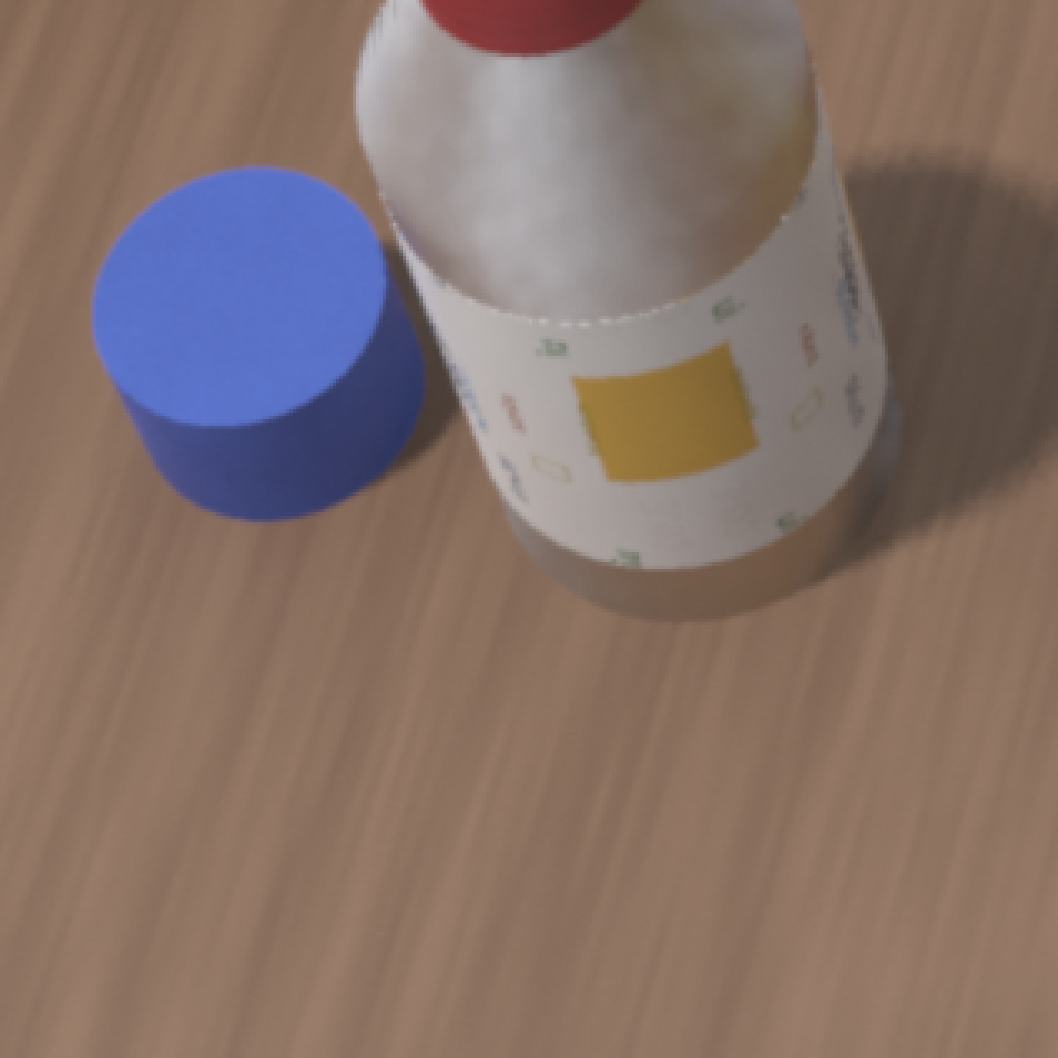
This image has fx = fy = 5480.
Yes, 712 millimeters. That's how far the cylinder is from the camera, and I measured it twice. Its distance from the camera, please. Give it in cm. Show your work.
Depth = 71.2 cm (given)
Answer: 71.2 cm
